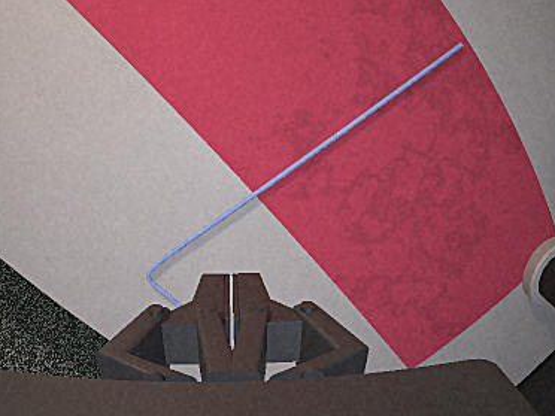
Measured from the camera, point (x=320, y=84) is 33.5 cm away.
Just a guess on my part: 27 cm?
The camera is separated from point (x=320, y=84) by 33.5 cm.
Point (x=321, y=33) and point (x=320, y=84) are 4.6 cm apart.
